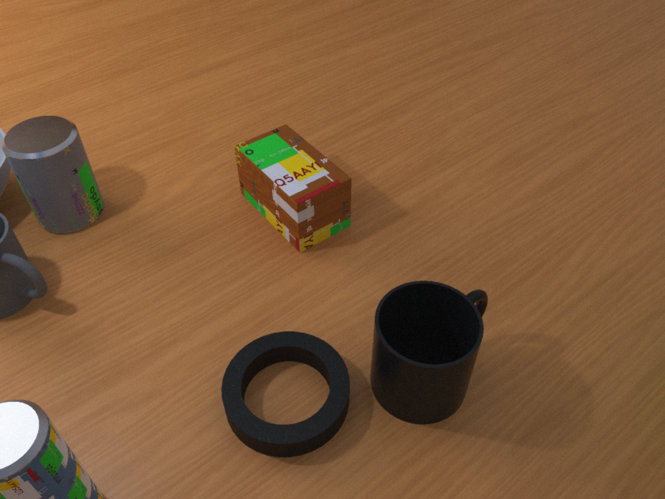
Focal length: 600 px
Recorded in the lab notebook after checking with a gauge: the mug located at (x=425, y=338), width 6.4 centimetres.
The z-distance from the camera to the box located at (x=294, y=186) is 49.4 centimetres.
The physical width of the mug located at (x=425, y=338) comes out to 6.4 centimetres.
